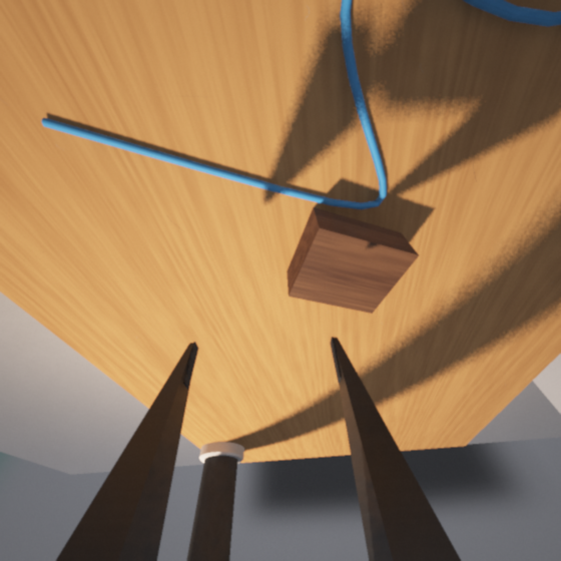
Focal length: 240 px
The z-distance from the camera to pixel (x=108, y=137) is 0.138 m.
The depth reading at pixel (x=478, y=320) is 0.256 m.
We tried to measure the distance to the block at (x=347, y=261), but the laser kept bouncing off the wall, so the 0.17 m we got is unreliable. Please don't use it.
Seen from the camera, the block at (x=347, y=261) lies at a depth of 0.165 m.
